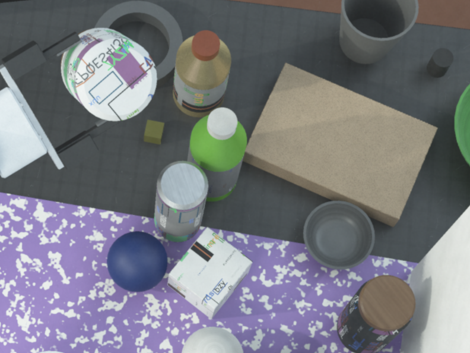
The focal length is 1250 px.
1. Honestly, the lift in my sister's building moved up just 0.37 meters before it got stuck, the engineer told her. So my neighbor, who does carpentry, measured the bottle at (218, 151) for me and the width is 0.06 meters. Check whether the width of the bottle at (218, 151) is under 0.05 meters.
no
